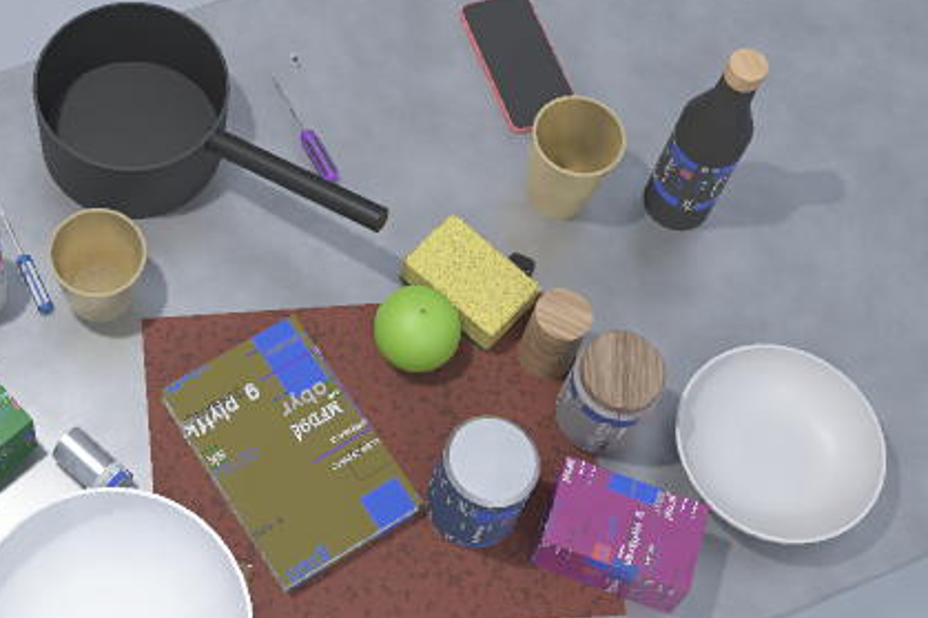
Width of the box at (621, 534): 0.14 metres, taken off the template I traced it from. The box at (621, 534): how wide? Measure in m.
0.14 metres
